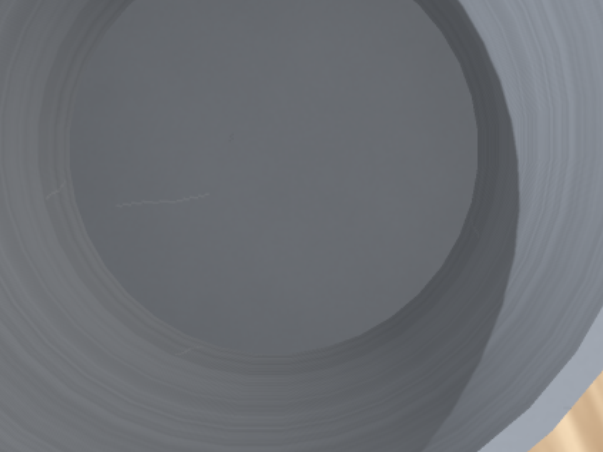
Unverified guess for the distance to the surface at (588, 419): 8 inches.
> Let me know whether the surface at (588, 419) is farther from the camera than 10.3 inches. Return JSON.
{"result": true}
